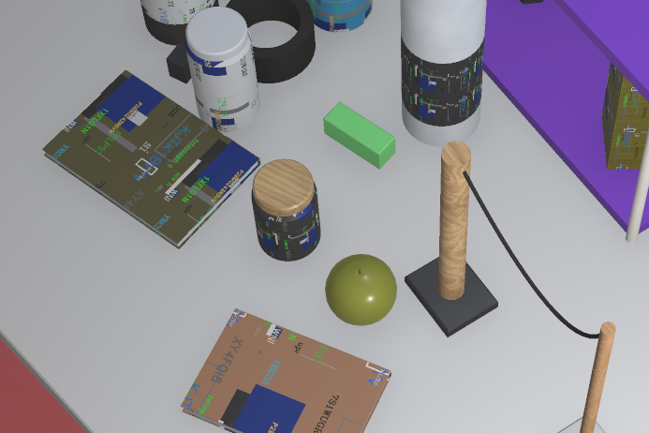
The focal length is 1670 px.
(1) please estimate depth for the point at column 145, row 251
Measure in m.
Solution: 1.79
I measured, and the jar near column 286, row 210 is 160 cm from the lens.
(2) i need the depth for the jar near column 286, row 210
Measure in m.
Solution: 1.6
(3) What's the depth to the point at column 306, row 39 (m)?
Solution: 1.77
